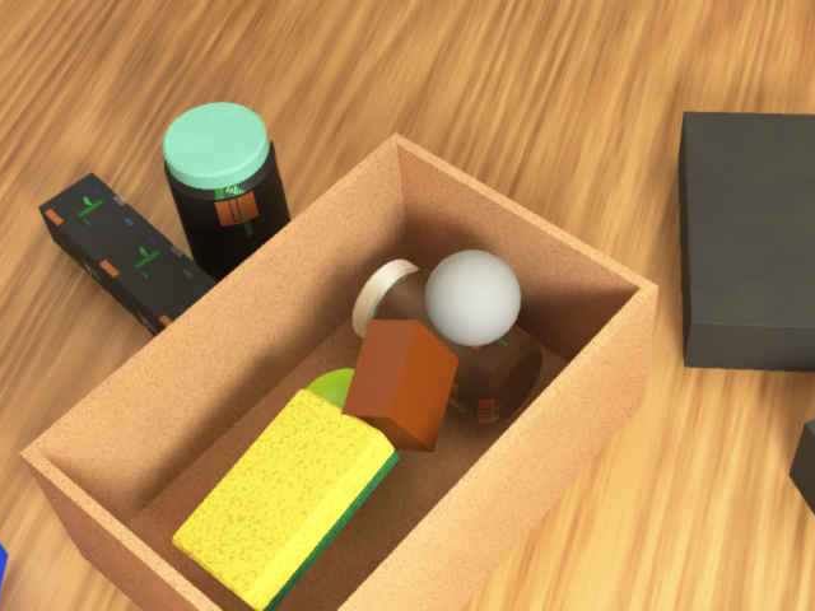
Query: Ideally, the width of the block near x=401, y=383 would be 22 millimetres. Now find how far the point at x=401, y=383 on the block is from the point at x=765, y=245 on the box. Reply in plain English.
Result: A string stretched from the point at x=765, y=245 on the box to the point at x=401, y=383 on the block would measure 280 millimetres.
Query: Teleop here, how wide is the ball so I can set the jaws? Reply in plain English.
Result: For the ball, the width is 55 millimetres.
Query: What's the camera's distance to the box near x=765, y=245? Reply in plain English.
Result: The box near x=765, y=245 has a depth from the camera of 839 millimetres.
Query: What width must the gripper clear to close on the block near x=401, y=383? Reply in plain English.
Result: The block near x=401, y=383 has a width of 57 millimetres.
